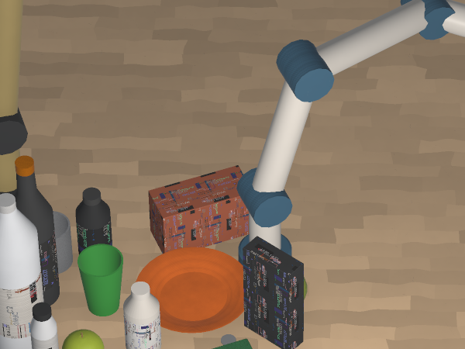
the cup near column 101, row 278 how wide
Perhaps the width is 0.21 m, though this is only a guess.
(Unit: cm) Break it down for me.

Depth ~ 467.1 cm
Endpoints: (81, 279), (121, 279)
Apparent size = 121 - 81 = 40 px
Focal length ~ 2900 px
Real size = depth * apparent size / focal length = 467.1 * 40 / 2900 = 6.4 cm
